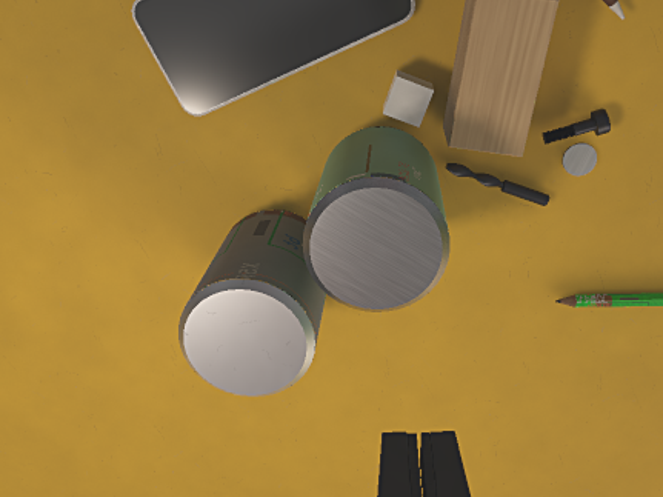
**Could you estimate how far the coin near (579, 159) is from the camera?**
Roughly 40.9cm.

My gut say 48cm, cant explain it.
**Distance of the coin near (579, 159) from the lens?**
Maybe 40.9cm.

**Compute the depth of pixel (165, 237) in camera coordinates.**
Roughly 45.9cm from the viewpoint.

